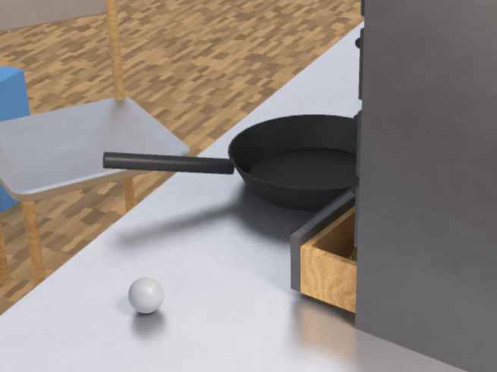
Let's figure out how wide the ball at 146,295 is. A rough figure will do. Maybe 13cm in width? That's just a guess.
Around 4cm, I'd say.

